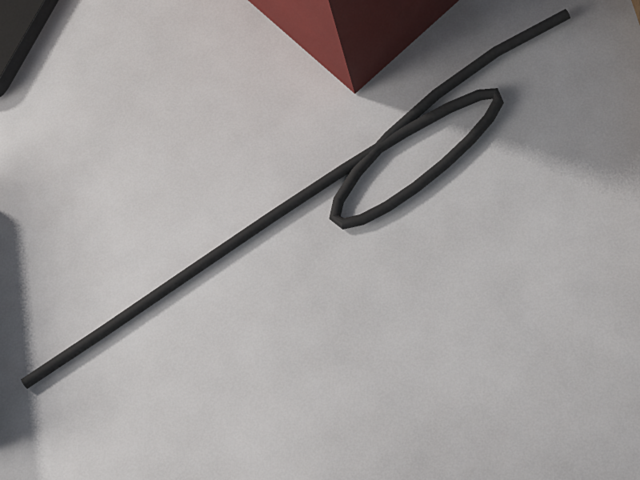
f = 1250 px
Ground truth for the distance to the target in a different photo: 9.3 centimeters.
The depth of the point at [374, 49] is 49.3 centimeters.
